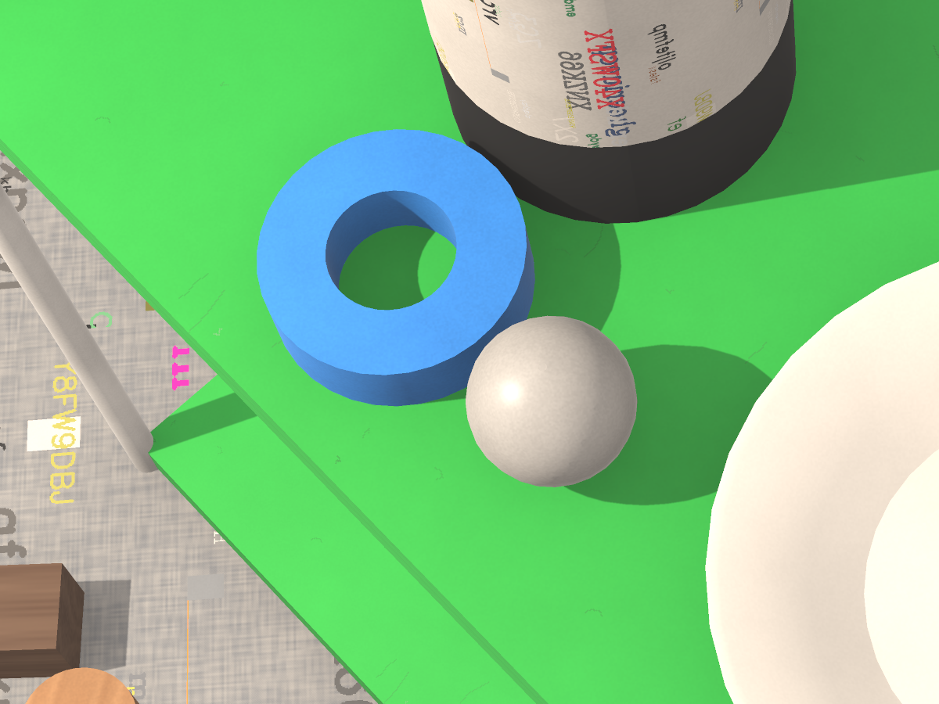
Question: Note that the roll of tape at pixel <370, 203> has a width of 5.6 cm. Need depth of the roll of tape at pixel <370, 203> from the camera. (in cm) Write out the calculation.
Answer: Actual span = 5.6 cm (your figure)
Edge pixels: (274, 322), (521, 212)
Apparent span = sqrt((521 - 274)^2 + (322 - 212)^2) = 270 px
Focal length: about 2850 px
Depth = focal length * actual span / apparent span = 2850 * 5.6 / 270 = 59.1 cm
